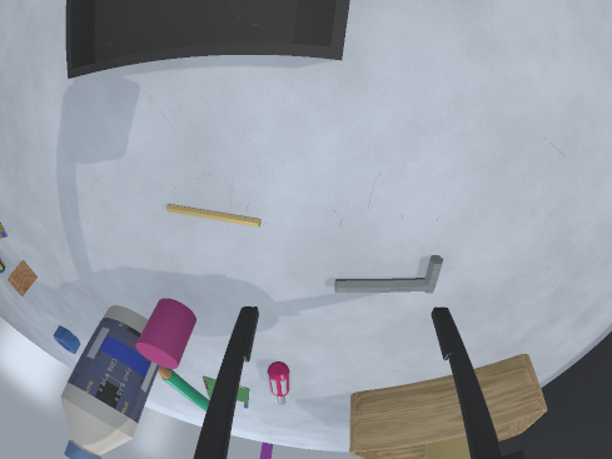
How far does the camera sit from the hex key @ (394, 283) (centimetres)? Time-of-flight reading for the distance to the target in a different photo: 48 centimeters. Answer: 14.2 centimeters
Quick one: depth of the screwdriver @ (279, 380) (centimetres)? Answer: 20.3 centimeters
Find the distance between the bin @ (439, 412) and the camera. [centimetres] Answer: 19.2 centimeters
